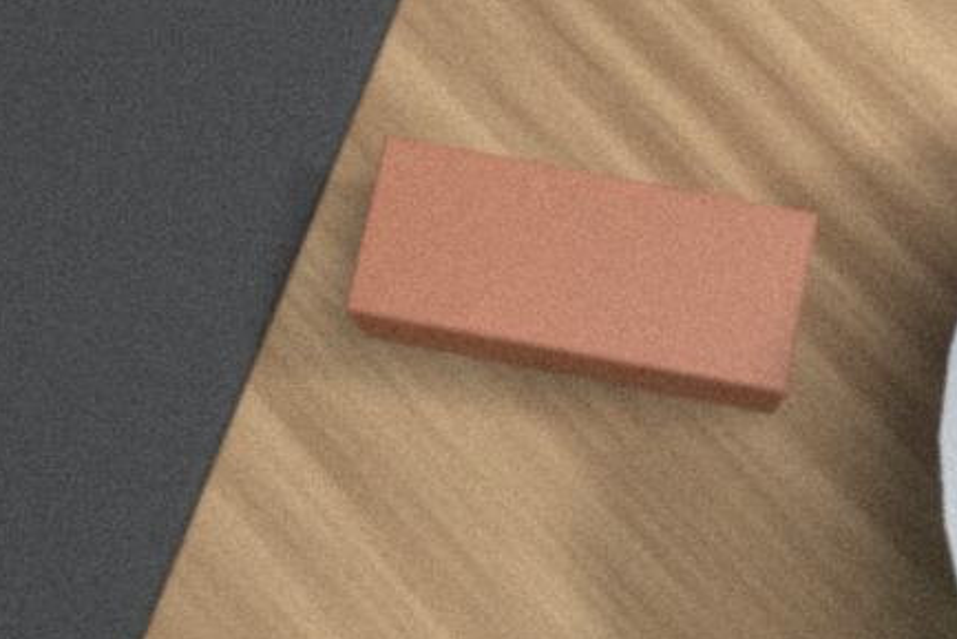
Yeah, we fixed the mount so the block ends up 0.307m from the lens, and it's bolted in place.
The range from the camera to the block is 0.307m.
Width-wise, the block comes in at 0.042m.
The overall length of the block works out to 0.088m.
